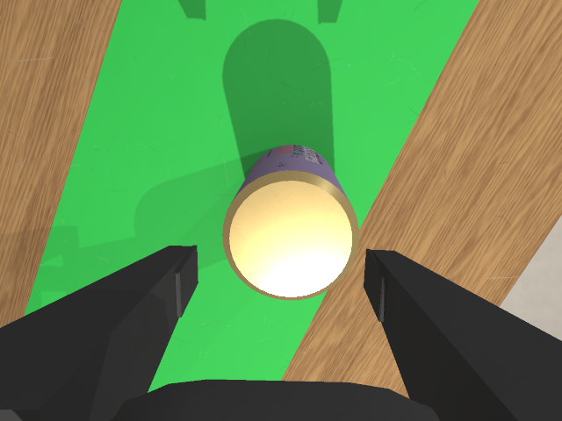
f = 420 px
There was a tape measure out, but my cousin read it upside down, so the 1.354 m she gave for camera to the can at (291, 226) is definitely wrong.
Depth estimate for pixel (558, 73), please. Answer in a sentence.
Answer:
Pixel (558, 73) sits 0.29 m from the camera.
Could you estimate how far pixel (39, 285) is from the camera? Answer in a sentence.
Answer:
Seen from the camera, pixel (39, 285) lies at a depth of 0.342 m.
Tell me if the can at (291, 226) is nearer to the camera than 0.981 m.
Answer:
yes
